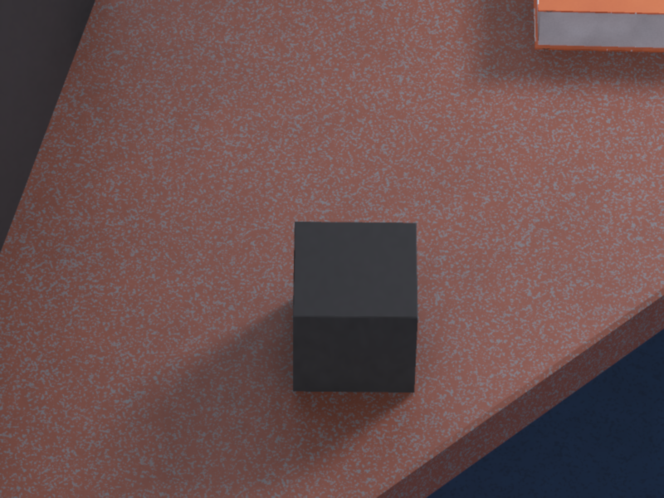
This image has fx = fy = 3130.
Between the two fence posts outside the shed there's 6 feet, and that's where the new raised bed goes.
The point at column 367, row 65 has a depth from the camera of 4.7 feet.
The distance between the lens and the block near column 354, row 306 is 4.2 feet.
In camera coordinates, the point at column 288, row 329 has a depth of 4.4 feet.
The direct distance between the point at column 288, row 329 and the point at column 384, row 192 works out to 0.3 feet.
